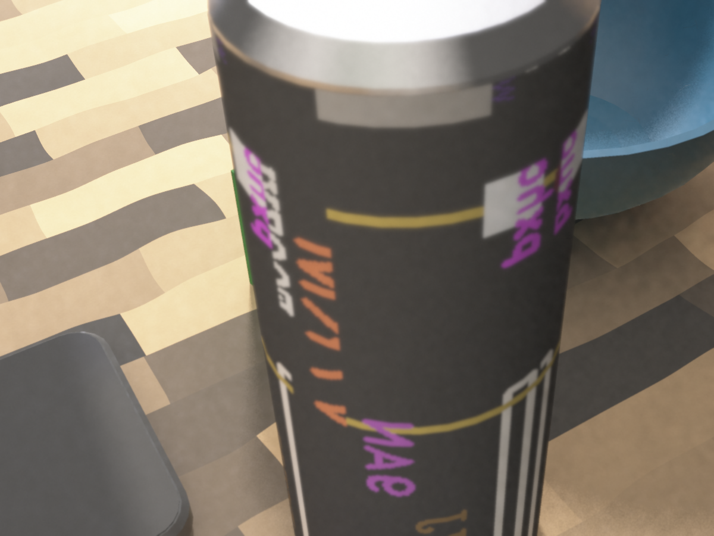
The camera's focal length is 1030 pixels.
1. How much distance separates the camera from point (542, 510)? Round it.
approximately 23 centimetres
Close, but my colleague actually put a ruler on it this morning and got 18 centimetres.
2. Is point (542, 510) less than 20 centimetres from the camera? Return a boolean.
true
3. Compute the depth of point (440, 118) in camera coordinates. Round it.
approximately 10 centimetres
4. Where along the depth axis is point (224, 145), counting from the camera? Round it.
approximately 26 centimetres
